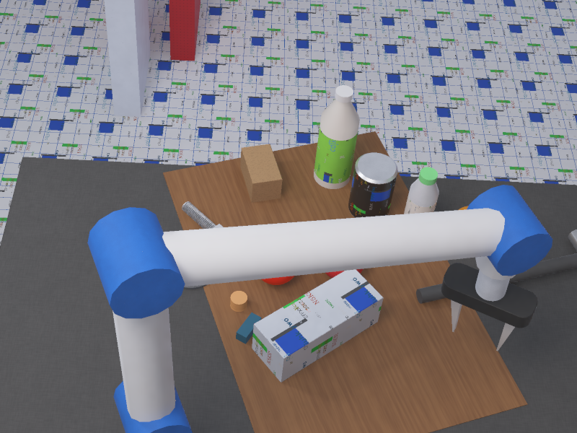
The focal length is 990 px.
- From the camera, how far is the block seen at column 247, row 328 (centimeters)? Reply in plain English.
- I'd estimate 156.3 centimetres.
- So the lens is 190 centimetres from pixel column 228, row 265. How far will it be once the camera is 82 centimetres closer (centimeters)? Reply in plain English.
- It works out to 108 centimetres.
